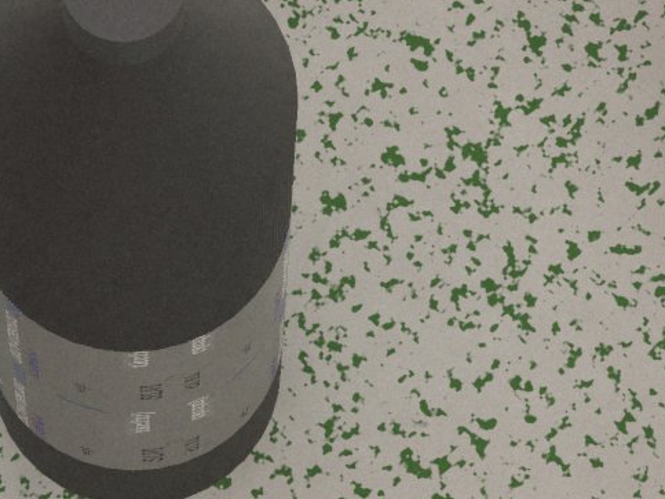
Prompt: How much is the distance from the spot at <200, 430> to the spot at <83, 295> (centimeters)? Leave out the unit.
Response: 13.7

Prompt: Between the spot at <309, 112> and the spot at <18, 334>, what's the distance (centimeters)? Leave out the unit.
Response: 19.2

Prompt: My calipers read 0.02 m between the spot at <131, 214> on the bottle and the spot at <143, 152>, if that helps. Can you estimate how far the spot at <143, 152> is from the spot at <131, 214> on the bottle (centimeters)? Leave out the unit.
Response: 2

